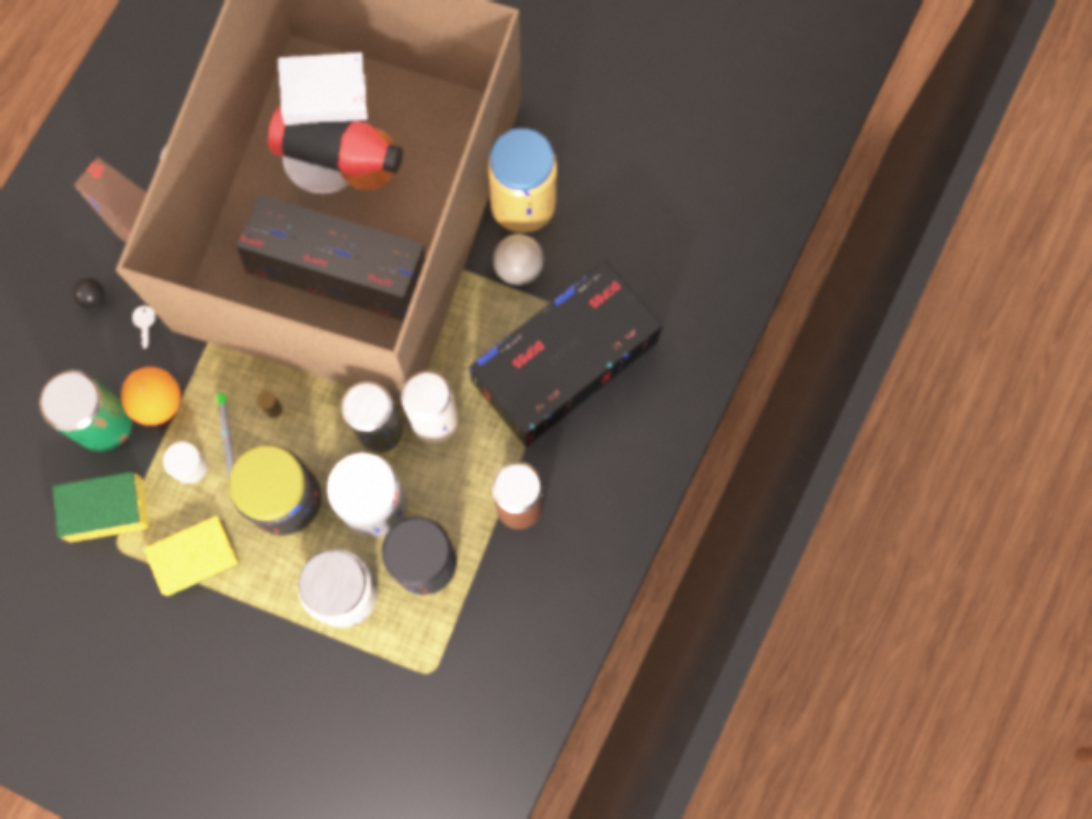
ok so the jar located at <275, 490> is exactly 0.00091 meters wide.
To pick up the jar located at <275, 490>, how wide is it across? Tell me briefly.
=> Roughly 0.08 meters. The 0.00091 meters figure must have the wrong number or unit.
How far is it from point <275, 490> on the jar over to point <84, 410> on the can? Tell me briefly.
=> Roughly 0.22 meters in a straight line.
